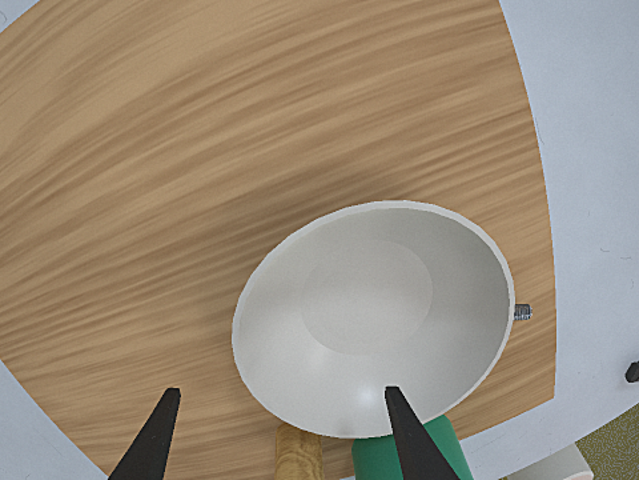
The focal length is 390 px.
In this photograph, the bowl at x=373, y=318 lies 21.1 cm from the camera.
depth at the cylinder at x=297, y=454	21.5 cm
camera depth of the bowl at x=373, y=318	21.1 cm
